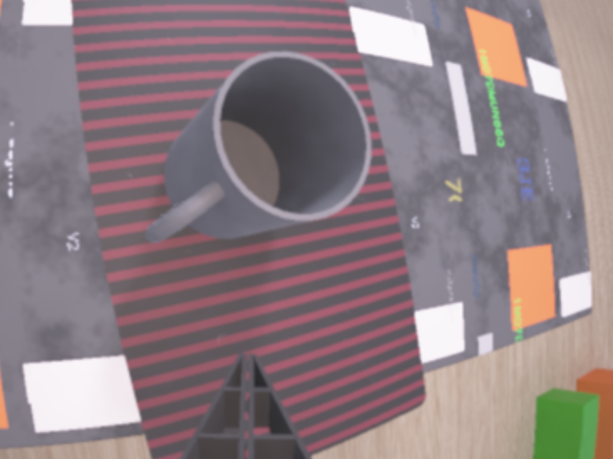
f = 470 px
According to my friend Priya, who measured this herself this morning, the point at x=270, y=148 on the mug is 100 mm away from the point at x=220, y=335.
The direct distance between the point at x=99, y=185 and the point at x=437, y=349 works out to 226 mm.
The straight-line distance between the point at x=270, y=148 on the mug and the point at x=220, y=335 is 100 mm.
